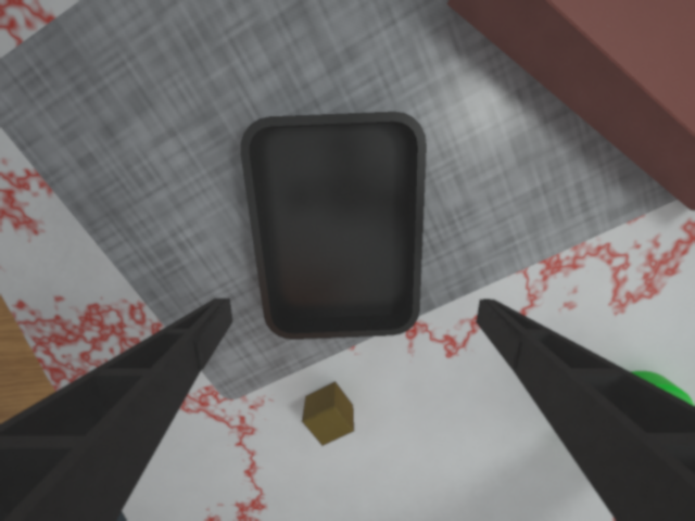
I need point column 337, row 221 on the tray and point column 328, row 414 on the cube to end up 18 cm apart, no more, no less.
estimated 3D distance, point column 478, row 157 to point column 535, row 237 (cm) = 7.9
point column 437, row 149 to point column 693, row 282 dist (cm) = 24.4
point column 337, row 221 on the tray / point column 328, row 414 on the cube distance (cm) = 15.7
